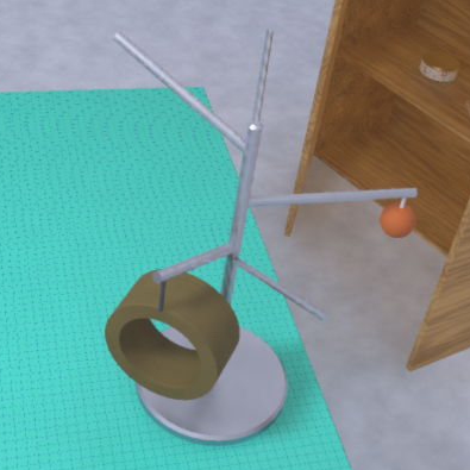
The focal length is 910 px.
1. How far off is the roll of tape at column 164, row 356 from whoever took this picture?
Estimated at 79.6 centimeters.
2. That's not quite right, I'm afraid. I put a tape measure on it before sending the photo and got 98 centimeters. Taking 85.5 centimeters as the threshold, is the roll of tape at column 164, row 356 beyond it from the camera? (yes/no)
yes
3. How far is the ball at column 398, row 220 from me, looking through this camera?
The depth is 93.9 centimeters.
